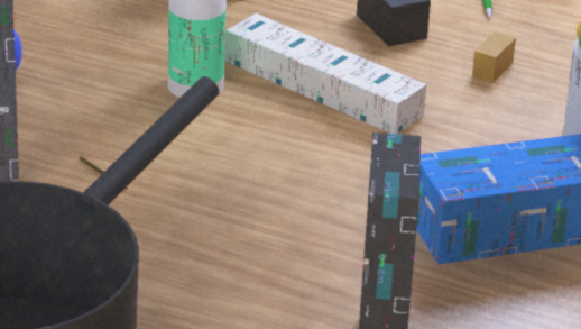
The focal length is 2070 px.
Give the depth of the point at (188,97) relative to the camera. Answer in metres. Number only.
1.71
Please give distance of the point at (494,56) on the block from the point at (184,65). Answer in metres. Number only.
0.3
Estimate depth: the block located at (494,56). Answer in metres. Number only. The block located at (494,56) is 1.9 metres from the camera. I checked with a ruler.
1.9
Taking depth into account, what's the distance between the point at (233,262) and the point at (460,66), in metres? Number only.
0.39
